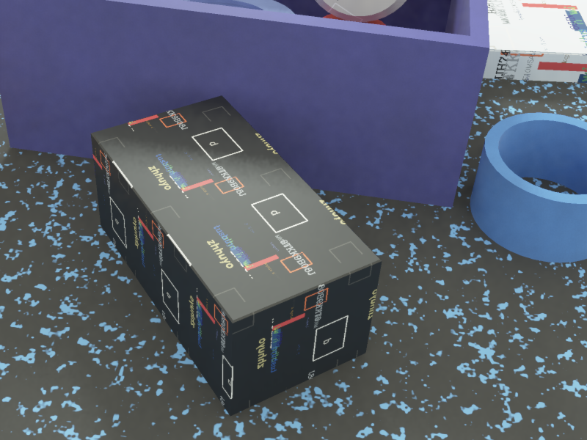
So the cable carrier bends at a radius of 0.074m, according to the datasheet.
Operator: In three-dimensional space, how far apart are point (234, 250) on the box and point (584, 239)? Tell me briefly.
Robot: About 0.23m, straight-line.
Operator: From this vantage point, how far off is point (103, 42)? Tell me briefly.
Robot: It's roughly 0.542m from the lens.
